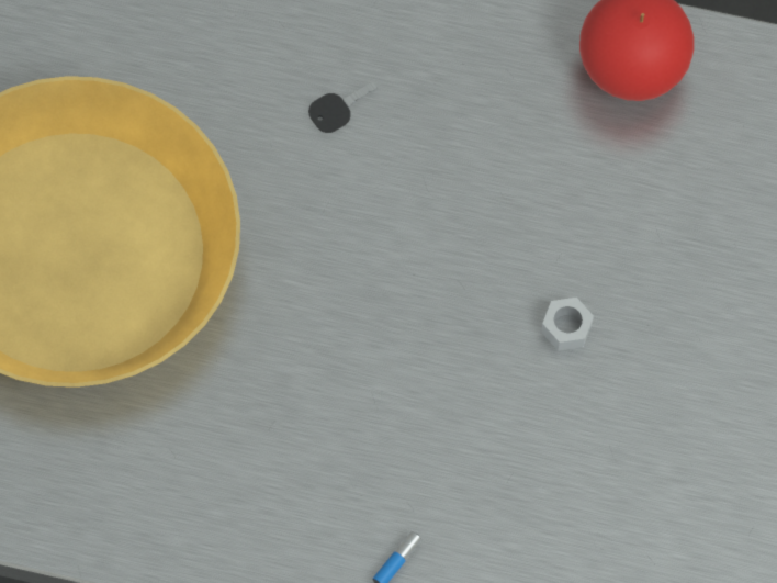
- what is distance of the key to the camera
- 2.96 m
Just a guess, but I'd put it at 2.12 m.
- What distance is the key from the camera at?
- 2.96 m
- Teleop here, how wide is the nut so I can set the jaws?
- 0.03 m
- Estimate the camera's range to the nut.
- 2.88 m
